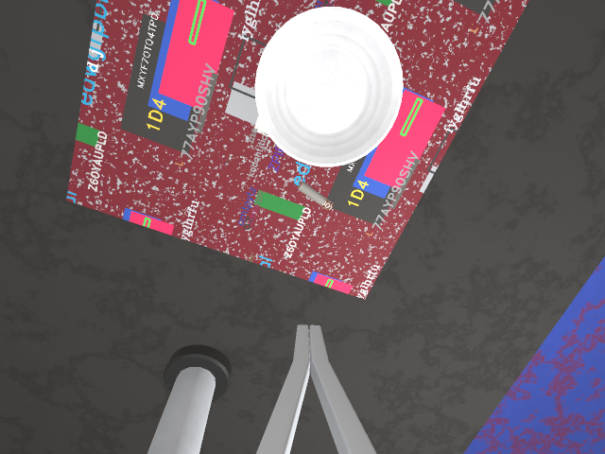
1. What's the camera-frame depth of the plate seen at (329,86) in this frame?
Roughly 0.336m.
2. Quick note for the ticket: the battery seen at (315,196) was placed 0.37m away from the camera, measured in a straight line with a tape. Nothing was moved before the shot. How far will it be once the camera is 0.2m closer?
That would be 0.17m.
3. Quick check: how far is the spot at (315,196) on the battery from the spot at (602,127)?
Straight line: 0.321m.
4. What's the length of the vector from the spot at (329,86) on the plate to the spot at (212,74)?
It comes to 0.117m.
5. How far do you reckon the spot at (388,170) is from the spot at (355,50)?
I get 0.127m.
